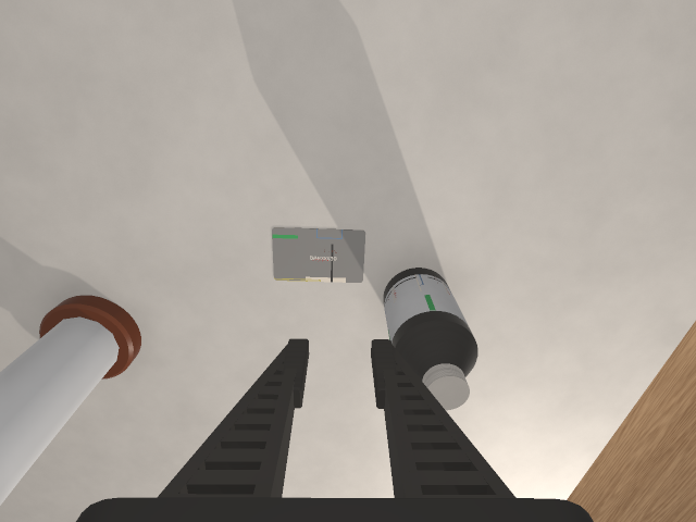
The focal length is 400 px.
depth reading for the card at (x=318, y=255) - 37.4 cm
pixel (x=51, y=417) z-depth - 30 cm
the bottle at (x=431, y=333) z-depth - 29.2 cm
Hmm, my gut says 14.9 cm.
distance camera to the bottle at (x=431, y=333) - 29.2 cm
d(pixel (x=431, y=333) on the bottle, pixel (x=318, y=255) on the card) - 13.5 cm
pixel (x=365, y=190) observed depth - 35.1 cm
